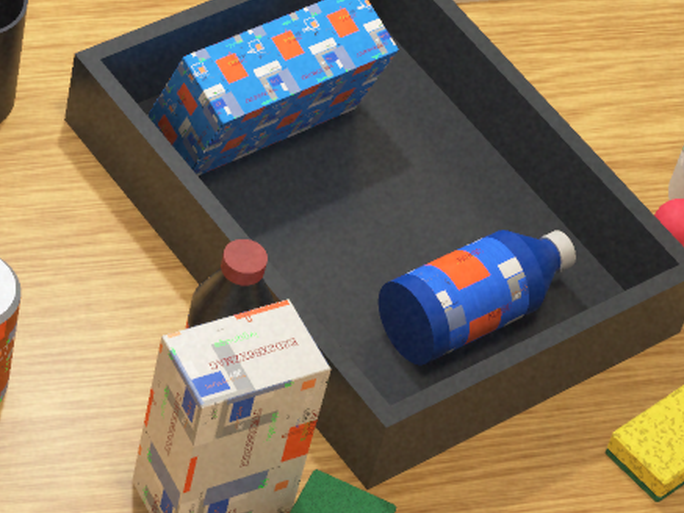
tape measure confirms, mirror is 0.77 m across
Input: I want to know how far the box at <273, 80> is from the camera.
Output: Close to 2.25 m.
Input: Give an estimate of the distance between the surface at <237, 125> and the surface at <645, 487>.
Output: Just about 0.4 m.
